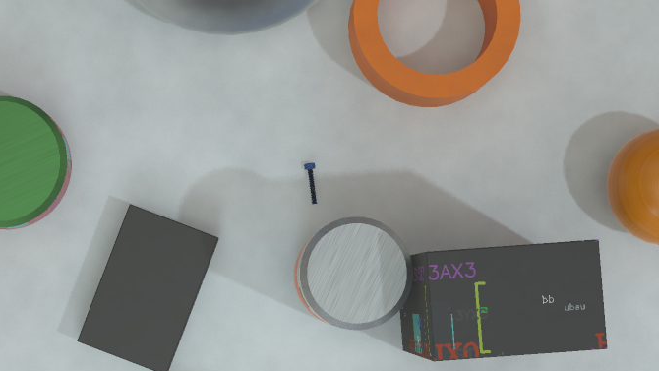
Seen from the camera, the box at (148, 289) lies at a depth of 97.9 cm.
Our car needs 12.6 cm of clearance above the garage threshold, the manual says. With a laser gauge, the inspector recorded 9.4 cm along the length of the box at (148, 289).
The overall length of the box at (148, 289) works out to 9.4 cm.
